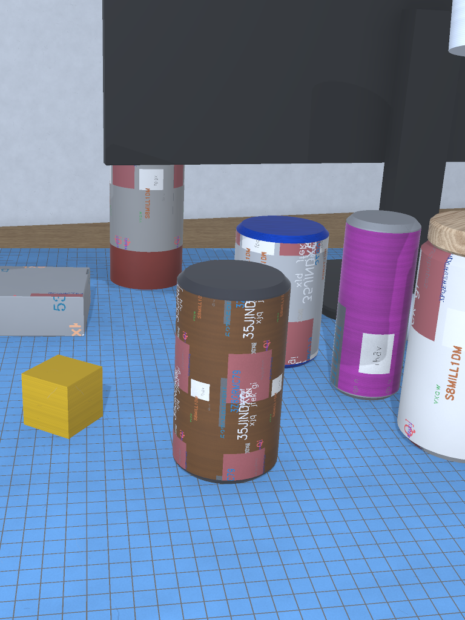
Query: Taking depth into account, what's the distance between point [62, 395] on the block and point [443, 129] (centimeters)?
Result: 47 centimetres
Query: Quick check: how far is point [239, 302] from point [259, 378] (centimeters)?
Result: 5 centimetres
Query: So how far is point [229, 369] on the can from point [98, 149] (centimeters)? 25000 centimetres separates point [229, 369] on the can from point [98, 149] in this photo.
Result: Roughly 351 centimetres. The 25000 centimetres figure must have the wrong number or unit.
